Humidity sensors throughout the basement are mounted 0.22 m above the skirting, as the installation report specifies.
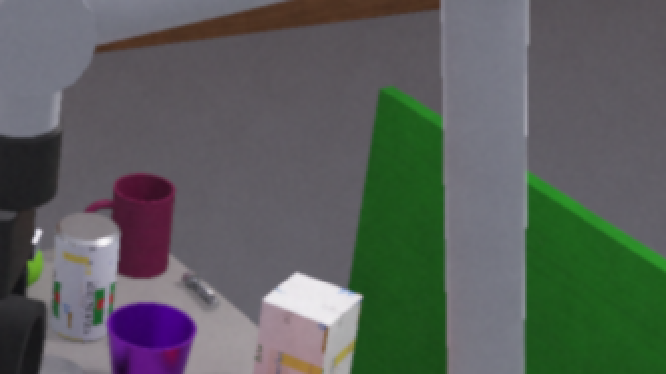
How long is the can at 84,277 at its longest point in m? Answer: 0.13
